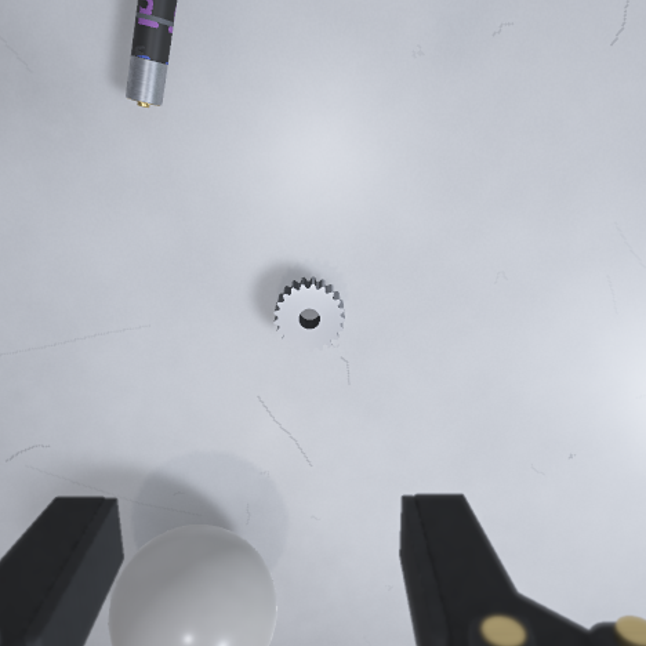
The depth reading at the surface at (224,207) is 0.208 metres.
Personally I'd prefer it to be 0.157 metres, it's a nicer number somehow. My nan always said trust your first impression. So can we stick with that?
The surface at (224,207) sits 0.208 metres from the camera.
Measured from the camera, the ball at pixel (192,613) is 0.195 metres away.
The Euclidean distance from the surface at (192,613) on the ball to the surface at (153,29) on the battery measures 0.171 metres.
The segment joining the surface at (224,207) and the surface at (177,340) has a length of 0.048 metres.
